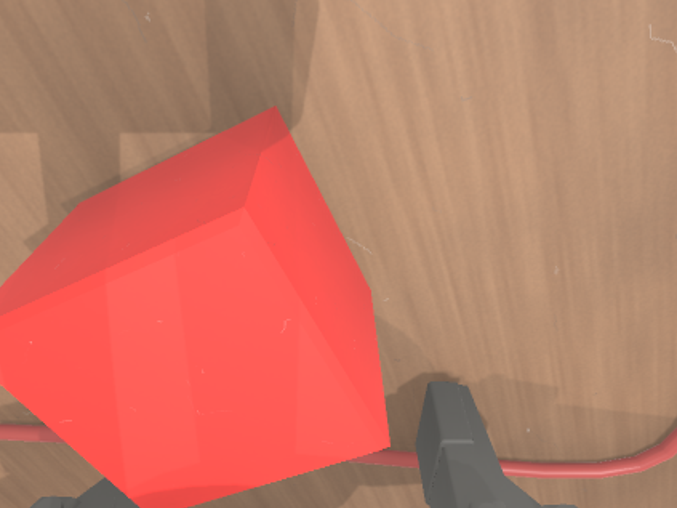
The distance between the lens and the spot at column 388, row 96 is 10 centimeters.
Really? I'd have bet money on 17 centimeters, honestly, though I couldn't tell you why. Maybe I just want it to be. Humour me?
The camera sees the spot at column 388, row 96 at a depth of 10 centimeters.
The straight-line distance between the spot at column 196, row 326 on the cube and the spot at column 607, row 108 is 8 centimeters.
